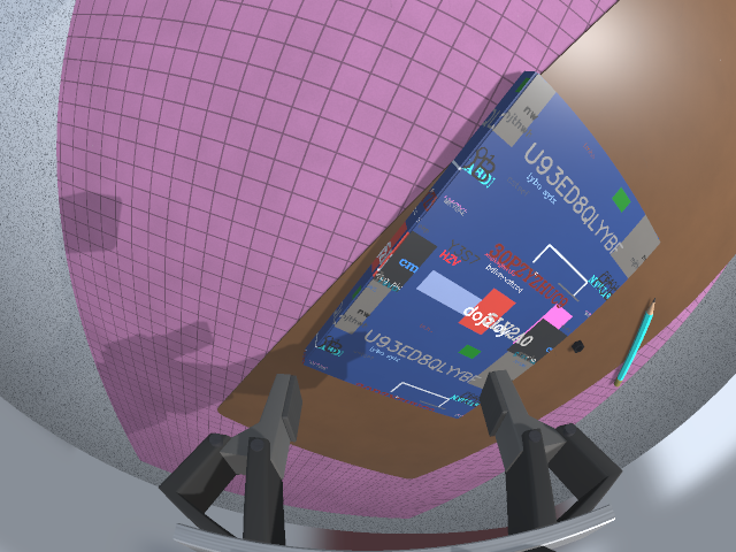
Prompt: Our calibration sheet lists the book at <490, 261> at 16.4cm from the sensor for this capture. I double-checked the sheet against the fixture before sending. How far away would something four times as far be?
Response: 65.6cm

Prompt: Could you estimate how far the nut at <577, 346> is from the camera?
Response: Around 22cm

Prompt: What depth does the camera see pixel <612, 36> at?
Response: Around 9.9cm

